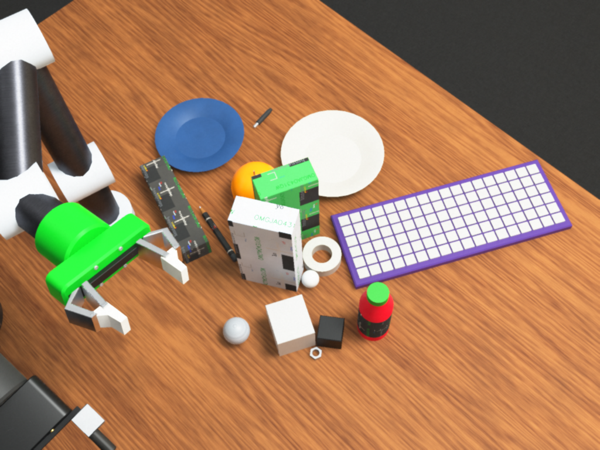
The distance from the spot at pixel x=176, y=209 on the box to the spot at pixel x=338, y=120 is 32 centimetres.
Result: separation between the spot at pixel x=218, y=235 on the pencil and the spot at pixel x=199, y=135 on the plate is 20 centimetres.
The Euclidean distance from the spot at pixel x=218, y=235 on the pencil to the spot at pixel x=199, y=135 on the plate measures 20 centimetres.
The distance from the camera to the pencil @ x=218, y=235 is 116.4 centimetres.
